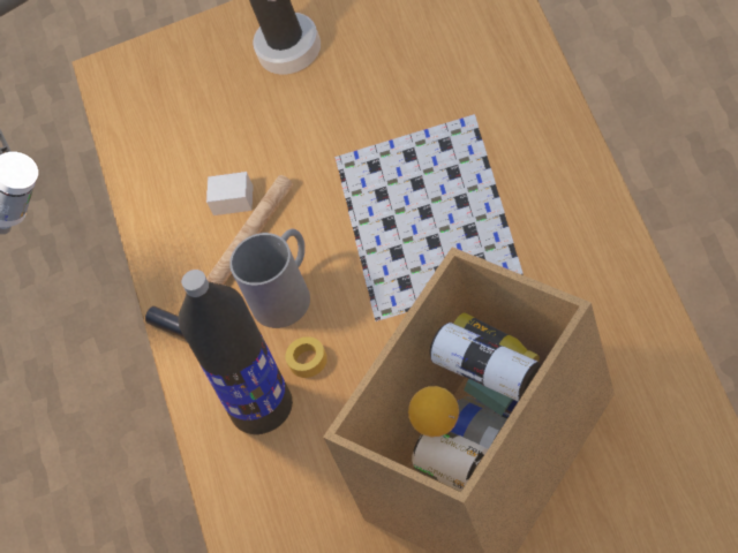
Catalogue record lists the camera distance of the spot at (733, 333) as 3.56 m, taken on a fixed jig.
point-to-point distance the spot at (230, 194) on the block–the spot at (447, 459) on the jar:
0.62 m.
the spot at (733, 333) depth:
3.56 m.
